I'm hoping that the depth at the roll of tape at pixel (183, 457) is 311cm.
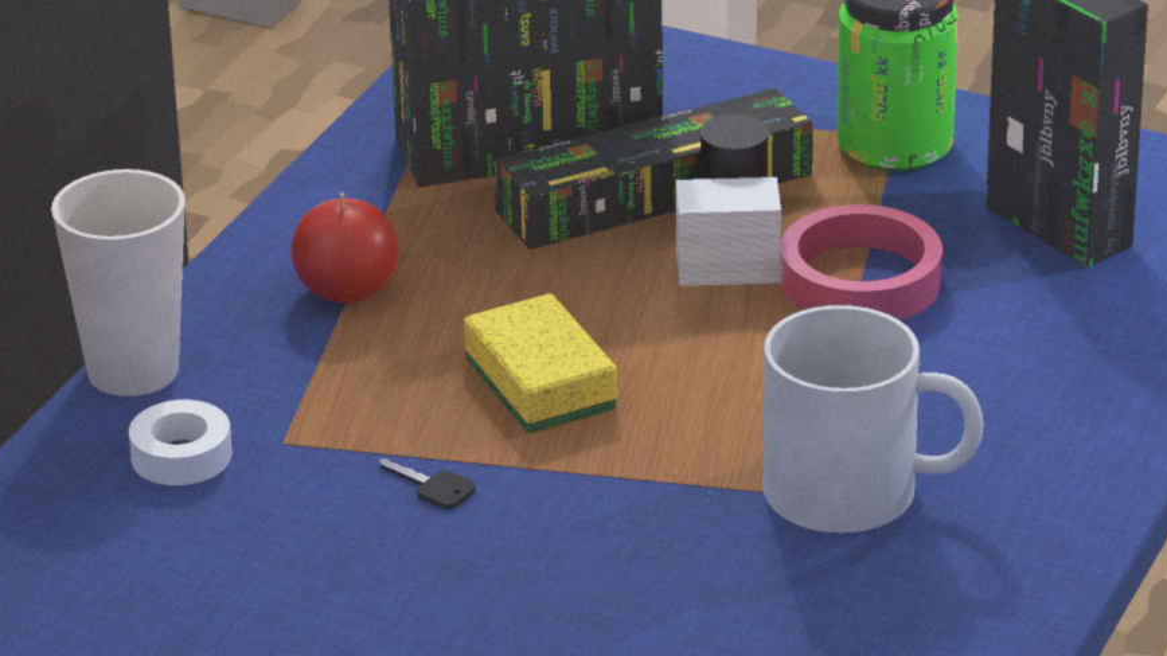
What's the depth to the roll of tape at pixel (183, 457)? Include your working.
True size ≈ 5.6 cm
Endpoints: (129, 442), (230, 442)
Size in pixels = 230 − 129 = 101 px
Focal length ≈ 4050 px
Distance from the camera = focal length × true size ÷ size in pixels = 4050 × 5.6 ÷ 101 = 224.6 cm
